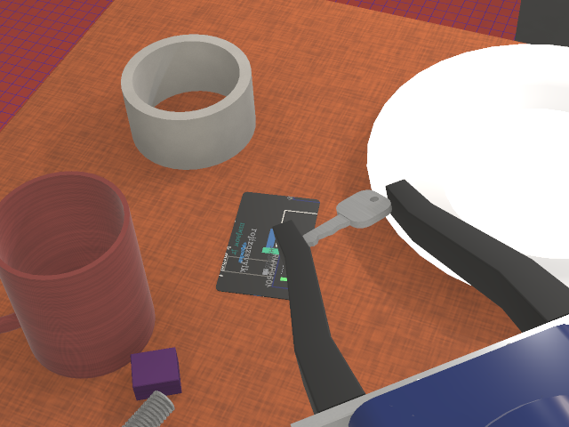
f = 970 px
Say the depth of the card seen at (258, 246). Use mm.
640 millimeters

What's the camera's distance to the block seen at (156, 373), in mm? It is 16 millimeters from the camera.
Roughly 562 millimeters. The 16 millimeters figure must have the wrong number or unit.

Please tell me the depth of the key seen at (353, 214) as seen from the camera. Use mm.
423 millimeters

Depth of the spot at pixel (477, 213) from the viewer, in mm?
646 millimeters

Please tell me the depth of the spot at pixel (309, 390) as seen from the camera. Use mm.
328 millimeters

